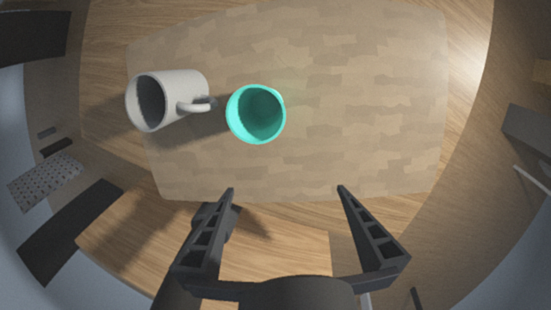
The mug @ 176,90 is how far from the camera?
I'd say 21.1 cm.
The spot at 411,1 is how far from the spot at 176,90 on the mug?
About 36.2 cm, straight-line.
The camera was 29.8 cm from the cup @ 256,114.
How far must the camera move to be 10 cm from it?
That comes to 19.8 cm.
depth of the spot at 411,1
Depth: 20.1 cm.
